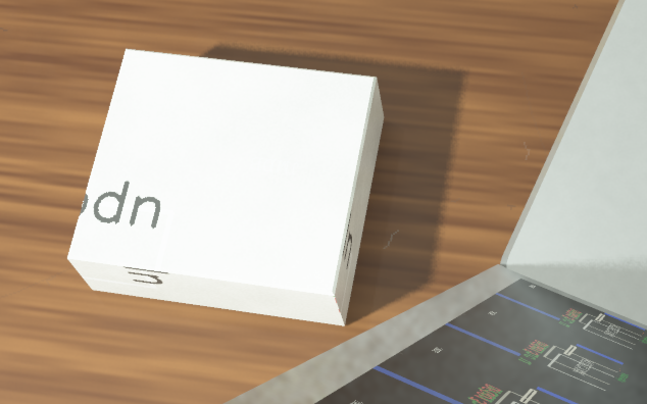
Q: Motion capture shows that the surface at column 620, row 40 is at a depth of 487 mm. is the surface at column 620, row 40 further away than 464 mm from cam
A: yep
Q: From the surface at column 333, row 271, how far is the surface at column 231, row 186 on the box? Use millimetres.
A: about 46 mm
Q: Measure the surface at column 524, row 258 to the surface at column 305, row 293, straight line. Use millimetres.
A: about 73 mm
